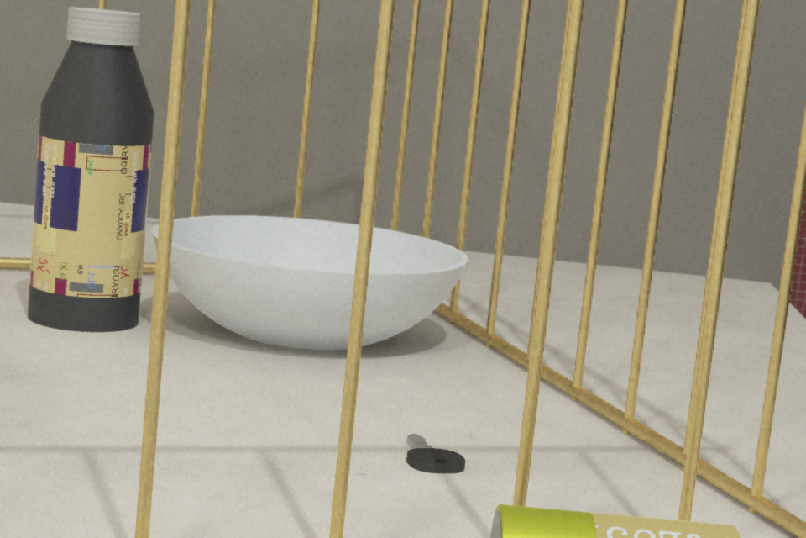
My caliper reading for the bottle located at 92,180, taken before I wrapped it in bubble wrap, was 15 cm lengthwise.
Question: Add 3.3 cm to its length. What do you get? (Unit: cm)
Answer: 18.3 cm

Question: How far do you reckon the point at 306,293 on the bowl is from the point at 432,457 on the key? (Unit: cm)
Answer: roughly 15.3 cm

